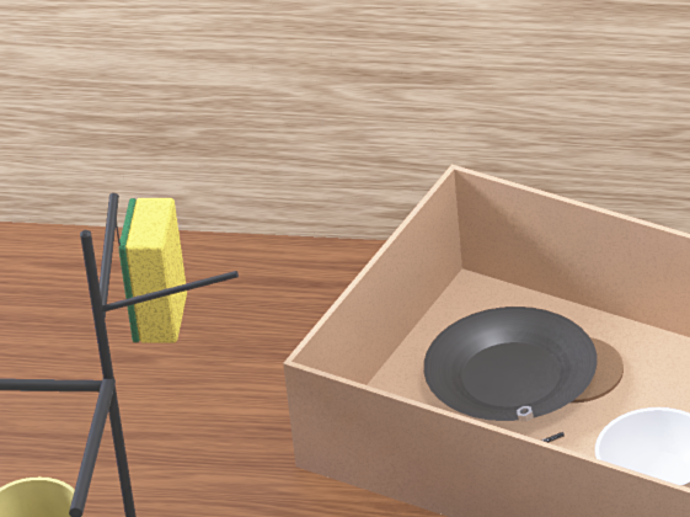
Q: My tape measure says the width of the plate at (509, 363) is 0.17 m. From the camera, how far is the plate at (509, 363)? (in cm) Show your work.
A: Physical size ≈ 17.0 cm (from the question)
Endpoints: (423, 363), (597, 363)
Size in pixels = 597 − 423 = 174 px
Focal length ≈ 4190 px
Distance = focal length × physical size ÷ size in pixels = 4190 × 17.0 ÷ 174 = 409.4 cm
